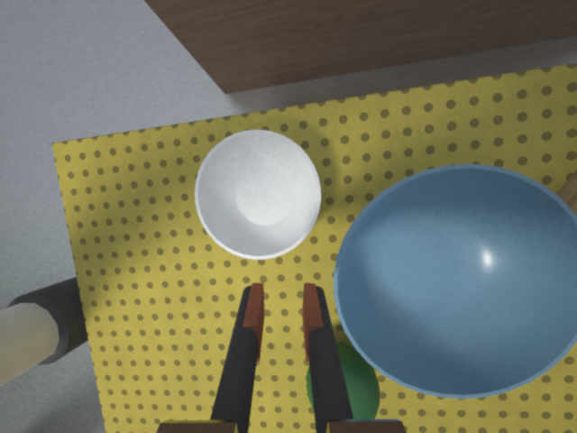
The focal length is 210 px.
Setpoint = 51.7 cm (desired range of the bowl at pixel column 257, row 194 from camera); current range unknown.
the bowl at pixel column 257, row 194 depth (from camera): 22.3 cm
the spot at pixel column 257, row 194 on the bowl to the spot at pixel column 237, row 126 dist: 7.4 cm
